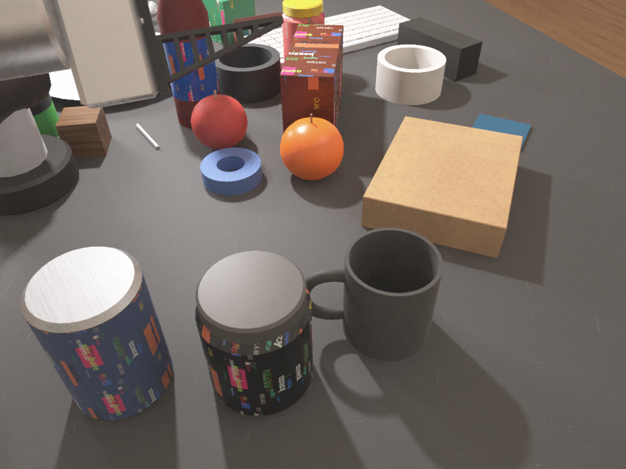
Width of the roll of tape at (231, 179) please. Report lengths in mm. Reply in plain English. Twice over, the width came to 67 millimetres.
The span of the roll of tape at (231, 179) from edge to edge is 67 millimetres.
